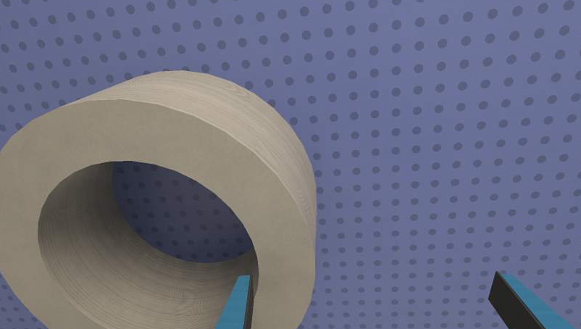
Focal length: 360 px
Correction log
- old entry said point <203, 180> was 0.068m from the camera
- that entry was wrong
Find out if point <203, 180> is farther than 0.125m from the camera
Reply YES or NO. NO
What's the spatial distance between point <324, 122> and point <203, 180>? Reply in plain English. Going straight from point <324, 122> to point <203, 180> covers 0.06m.
